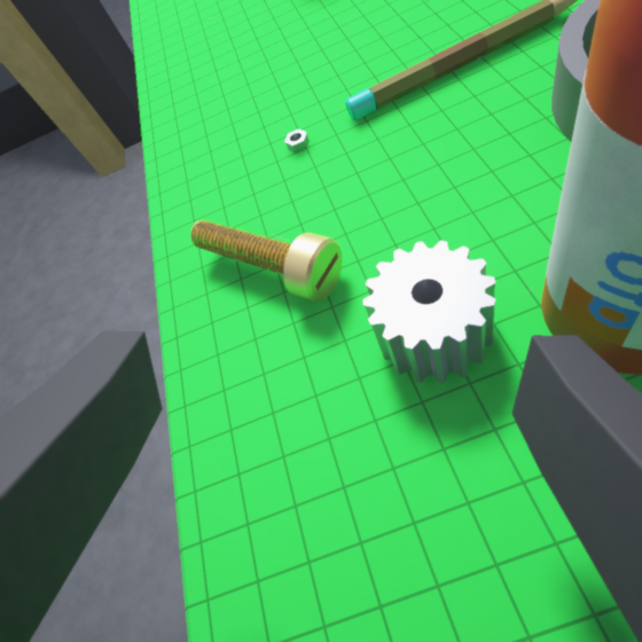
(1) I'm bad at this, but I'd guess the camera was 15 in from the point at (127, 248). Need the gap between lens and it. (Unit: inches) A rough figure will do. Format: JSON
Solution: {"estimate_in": 66}
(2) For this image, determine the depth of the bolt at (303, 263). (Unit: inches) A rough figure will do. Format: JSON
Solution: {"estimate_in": 6}
